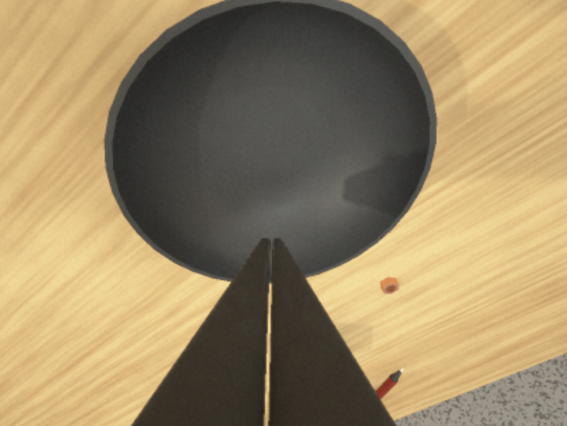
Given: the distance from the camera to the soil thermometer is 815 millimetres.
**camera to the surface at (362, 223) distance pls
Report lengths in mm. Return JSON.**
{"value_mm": 202}

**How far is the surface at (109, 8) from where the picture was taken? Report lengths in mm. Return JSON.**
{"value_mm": 144}

